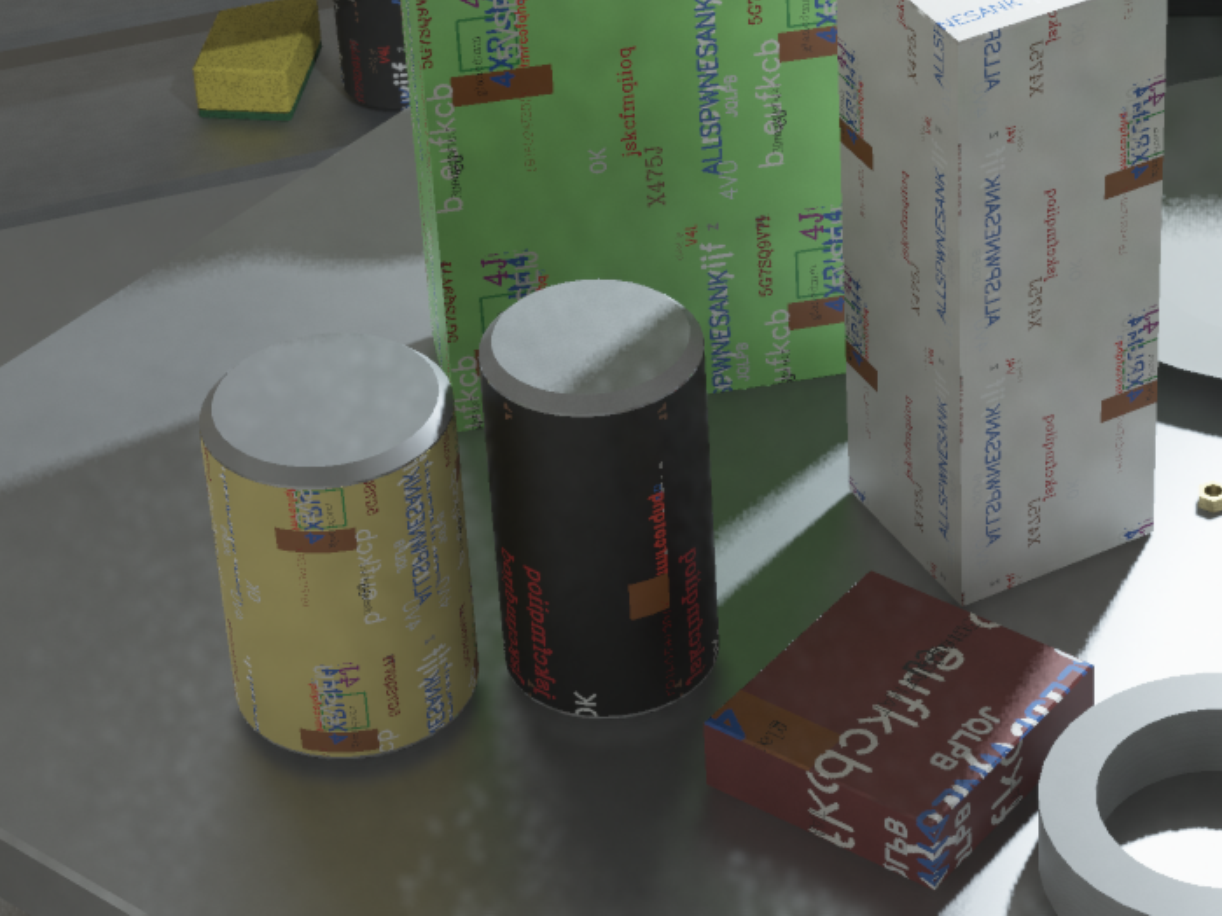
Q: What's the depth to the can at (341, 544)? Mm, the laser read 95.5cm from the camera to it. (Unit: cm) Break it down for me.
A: Distance from the camera ≈ 95.5 cm (as stated)
So the depth is 95.5 cm.
